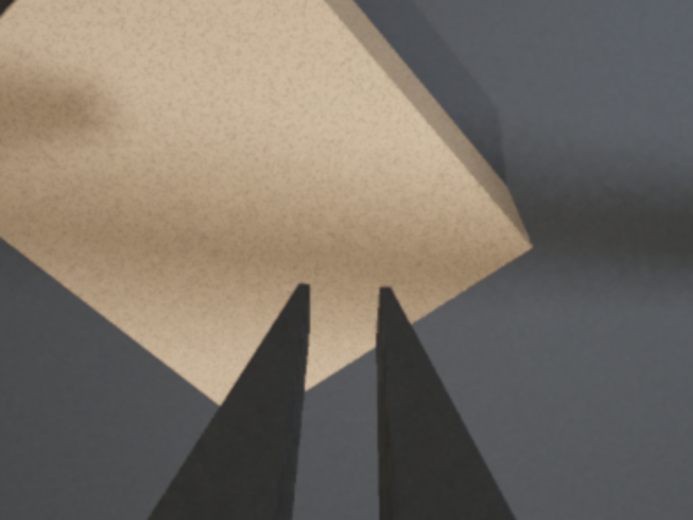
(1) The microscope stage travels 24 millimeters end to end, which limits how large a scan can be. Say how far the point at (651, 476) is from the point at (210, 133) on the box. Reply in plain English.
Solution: The distance is about 351 millimeters.
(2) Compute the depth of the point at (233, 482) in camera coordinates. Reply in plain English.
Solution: It's roughly 91 millimeters from the lens.
